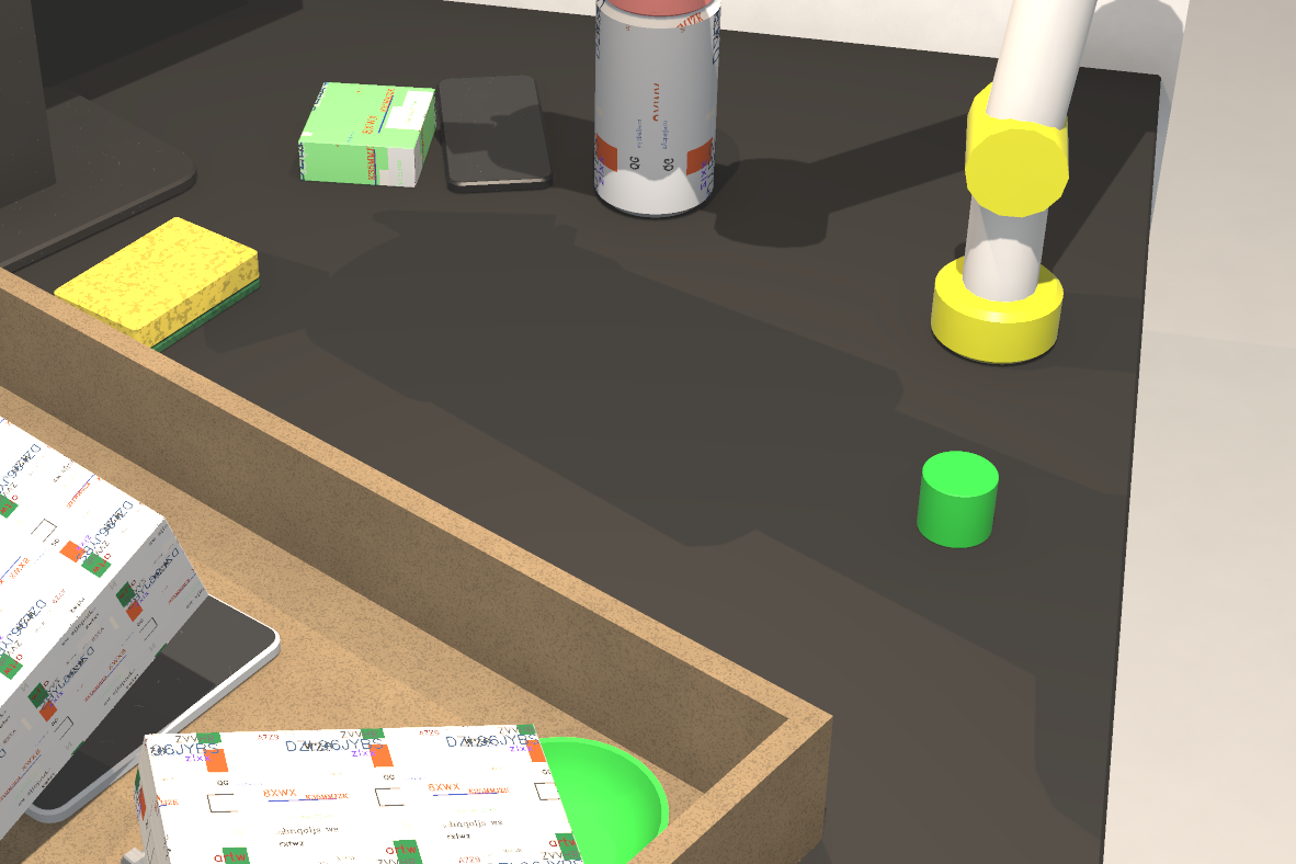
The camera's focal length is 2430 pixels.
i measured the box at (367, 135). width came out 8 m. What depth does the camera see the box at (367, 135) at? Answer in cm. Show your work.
8 m can't be right, so I'll go by the picture.
True size ≈ 8.3 cm
Endpoints: (302, 130), (431, 138)
Apparent size = √((431 − 302)² + (138 − 130)²) = 129 px
Depth = focal length × true size / apparent size = 2430 × 8.3 / 129 = 156.3 cm
